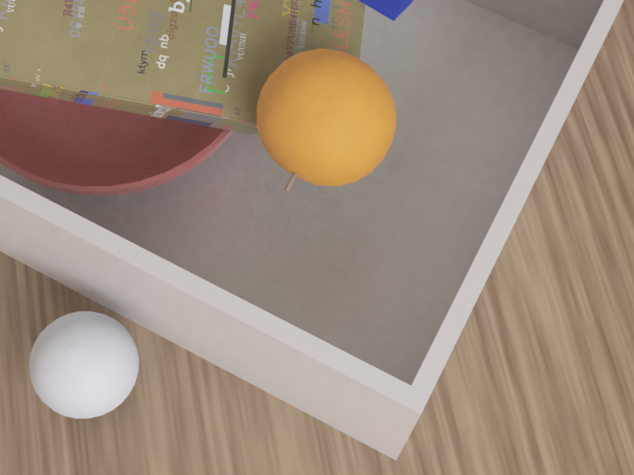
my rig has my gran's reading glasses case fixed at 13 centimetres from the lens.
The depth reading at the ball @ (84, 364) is 48 centimetres.
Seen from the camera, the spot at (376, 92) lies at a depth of 46 centimetres.
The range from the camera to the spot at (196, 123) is 52 centimetres.
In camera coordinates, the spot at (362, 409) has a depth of 46 centimetres.
